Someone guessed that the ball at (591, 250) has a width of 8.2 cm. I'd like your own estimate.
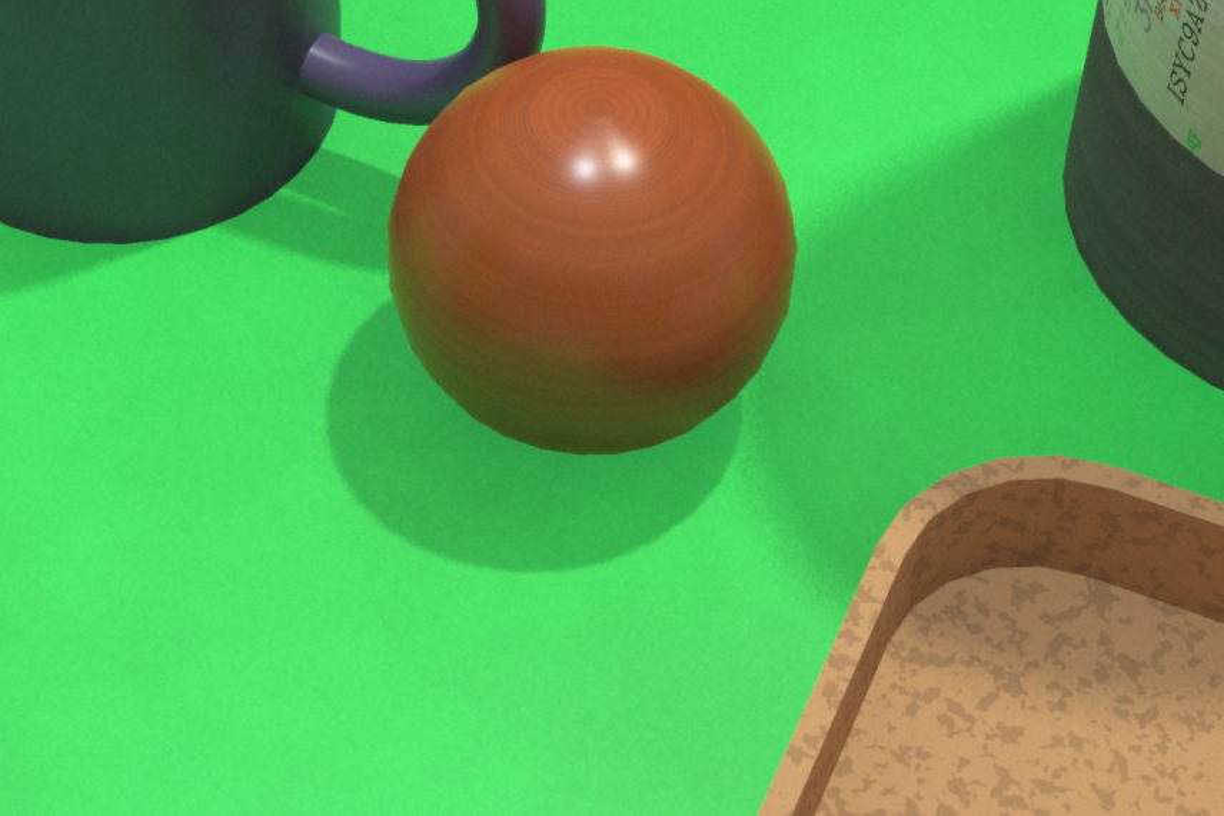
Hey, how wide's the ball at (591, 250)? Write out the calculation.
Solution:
Distance from the camera ~ 46.1 cm
Edges: (388, 250), (795, 250)
Size in pixels = 795 - 388 = 407 px
Focal length ~ 3390 px
Physical size = distance from the camera * size in pixels / focal length = 46.1 * 407 / 3390 = 5.5 cm
